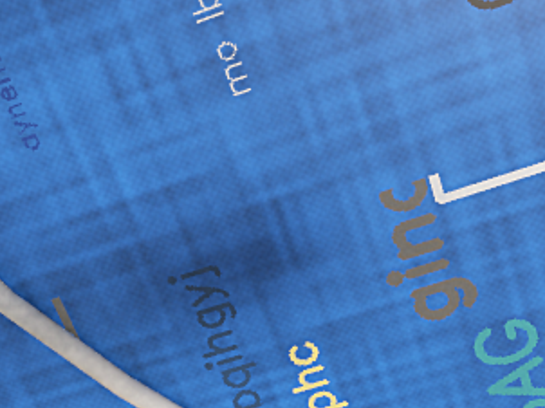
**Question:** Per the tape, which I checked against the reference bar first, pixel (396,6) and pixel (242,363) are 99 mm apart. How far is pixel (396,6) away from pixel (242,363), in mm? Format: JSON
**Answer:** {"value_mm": 99}

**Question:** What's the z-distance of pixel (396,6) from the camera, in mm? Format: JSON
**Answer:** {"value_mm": 200}

